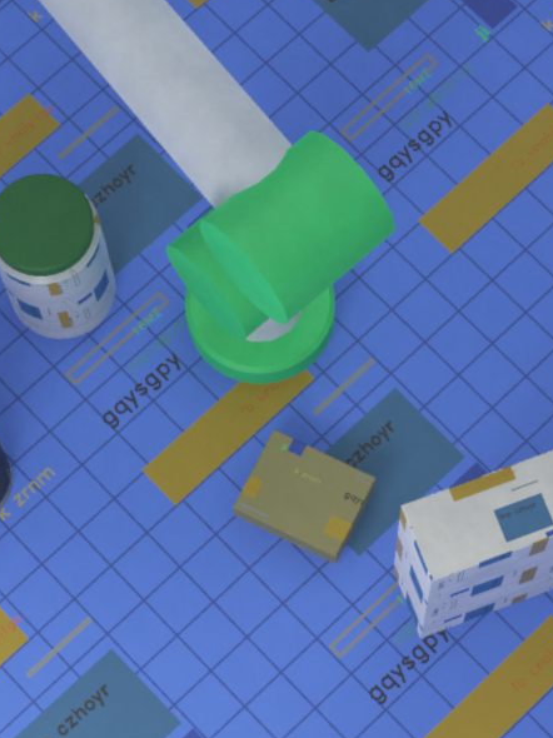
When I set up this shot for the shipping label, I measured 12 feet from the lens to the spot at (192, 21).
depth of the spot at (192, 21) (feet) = 12
